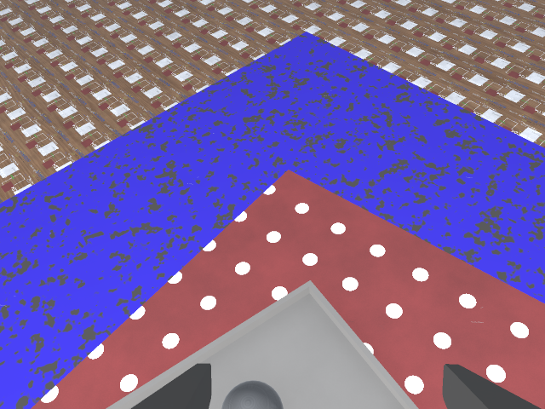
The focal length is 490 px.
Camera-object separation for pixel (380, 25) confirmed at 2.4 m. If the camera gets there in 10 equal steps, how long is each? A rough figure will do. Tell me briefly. Going by the figure you gave, it's 0.24 m.
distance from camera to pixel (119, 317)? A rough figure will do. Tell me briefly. 0.42 m from the camera.
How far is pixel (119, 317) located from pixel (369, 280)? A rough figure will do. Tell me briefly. 0.21 m
